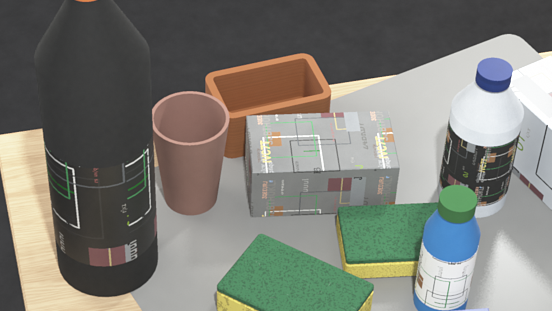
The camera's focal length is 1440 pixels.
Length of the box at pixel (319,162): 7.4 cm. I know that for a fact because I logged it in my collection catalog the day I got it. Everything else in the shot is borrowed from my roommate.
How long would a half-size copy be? 3.7 cm.
